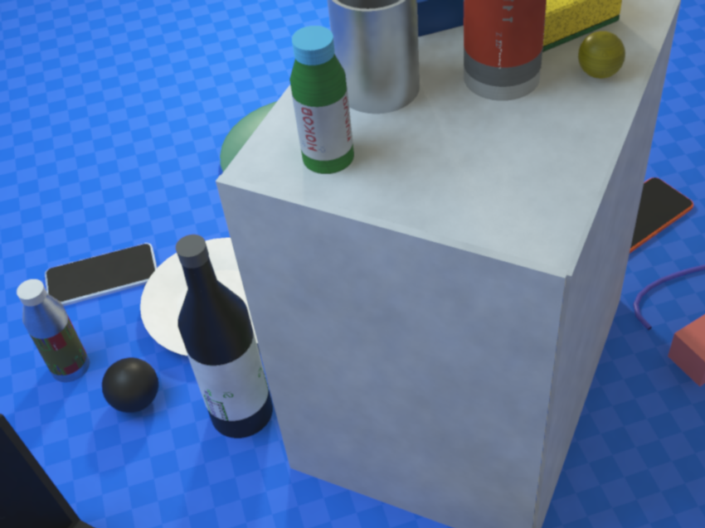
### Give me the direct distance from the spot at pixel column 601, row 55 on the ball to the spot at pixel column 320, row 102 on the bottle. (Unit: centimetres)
roughly 25 cm

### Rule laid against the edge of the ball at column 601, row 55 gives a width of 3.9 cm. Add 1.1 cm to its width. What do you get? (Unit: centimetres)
5 cm

